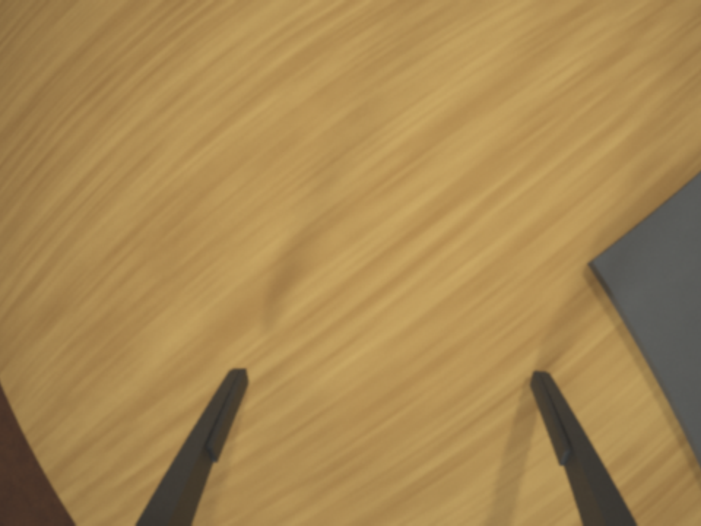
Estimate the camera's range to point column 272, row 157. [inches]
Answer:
4.6 in
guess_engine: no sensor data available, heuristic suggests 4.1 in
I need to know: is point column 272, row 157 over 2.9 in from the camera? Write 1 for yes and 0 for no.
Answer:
1
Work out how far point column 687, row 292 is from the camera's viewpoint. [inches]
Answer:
3.6 in
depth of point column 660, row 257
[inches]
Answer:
3.7 in
